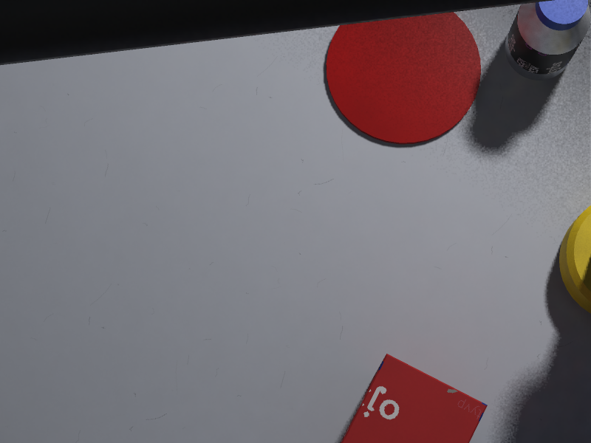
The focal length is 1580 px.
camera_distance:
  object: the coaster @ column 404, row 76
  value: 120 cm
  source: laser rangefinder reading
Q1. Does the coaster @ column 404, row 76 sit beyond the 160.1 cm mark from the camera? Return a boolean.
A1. False

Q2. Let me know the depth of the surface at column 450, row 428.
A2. 99.6 cm

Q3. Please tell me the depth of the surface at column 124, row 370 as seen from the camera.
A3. 116.1 cm

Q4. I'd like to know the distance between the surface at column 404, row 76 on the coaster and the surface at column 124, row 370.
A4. 30.6 cm

